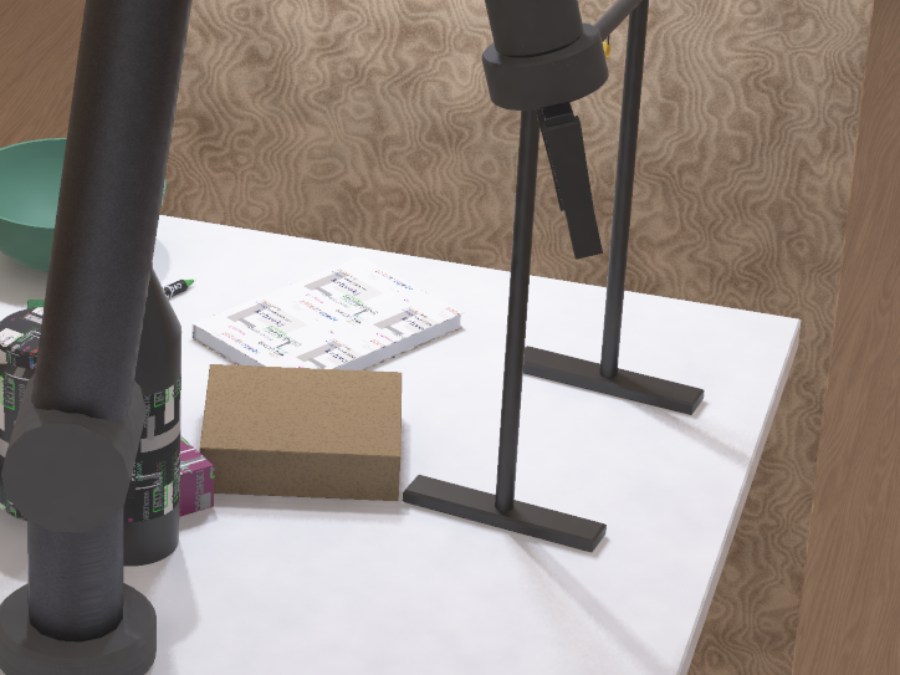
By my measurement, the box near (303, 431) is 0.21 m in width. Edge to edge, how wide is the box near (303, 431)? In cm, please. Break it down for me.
Actual span: about 21.0 cm (your figure)
So the width is 21.0 cm.
